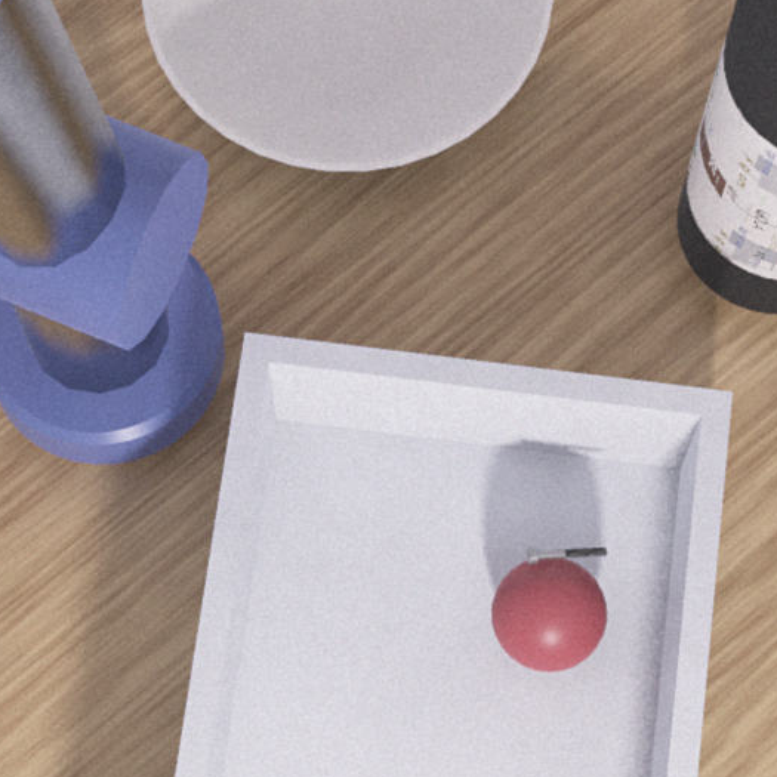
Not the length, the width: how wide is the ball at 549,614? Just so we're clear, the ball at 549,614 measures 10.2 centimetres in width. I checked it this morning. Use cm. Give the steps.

True span ≈ 10.2 cm (from the question)
No estimate is needed, so the answer is 10.2 cm.
